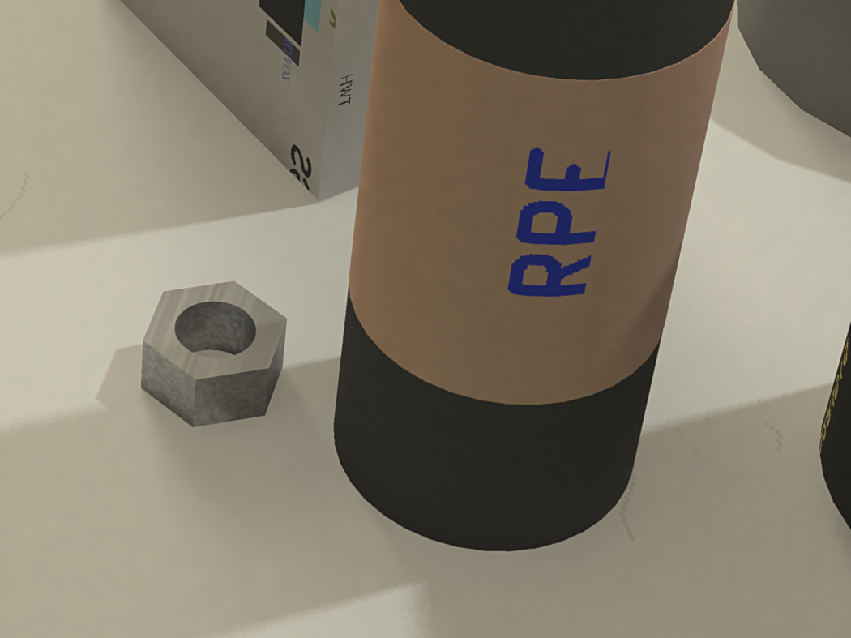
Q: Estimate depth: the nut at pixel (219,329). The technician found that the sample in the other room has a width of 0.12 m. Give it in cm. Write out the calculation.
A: Physical span ~ 2.8 cm
Opposite edges: (143, 350), (283, 358)
Apparent span = sqrt((283 - 143)**2 + (358 - 350)**2) = 140 px
Focal length ~ 2800 px
Distance = focal length * physical span / apparent span = 2800 * 2.8 / 140 = 56.0 cm
